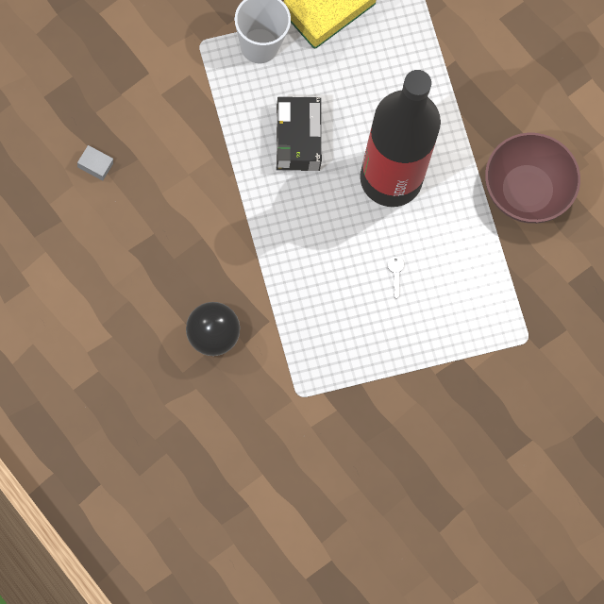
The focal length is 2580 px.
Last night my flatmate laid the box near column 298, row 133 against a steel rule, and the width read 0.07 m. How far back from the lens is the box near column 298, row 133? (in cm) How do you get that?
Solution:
Physical span ≈ 7.0 cm (from the question)
Endpoints: (276, 133), (321, 133)
Span in the image = 321 - 276 = 45 px
Depth = focal length · physical span / span in the image = 2580 · 7.0 / 45 = 401.3 cm
